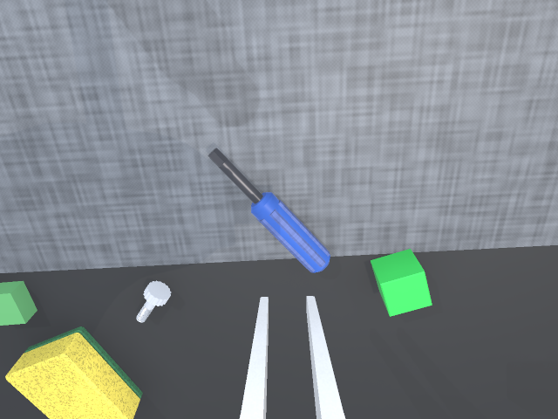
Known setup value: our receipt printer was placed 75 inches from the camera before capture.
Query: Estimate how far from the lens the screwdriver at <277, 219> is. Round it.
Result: About 10 inches from the camera.
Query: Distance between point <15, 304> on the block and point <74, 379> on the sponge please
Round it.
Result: They're about 3 inches apart.
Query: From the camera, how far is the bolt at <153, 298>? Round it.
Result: Its depth is about 11 inches.
